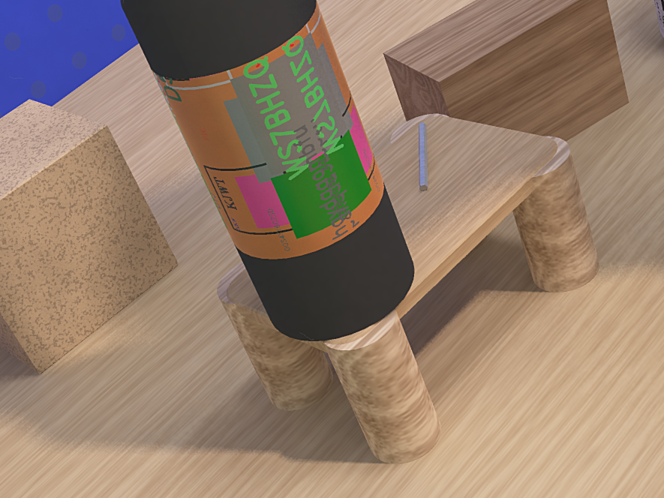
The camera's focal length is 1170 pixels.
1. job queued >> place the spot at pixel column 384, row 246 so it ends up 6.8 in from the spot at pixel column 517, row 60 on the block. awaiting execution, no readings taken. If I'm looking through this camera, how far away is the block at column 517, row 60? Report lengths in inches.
22.4
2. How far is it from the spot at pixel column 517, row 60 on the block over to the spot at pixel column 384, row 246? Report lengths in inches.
7.2
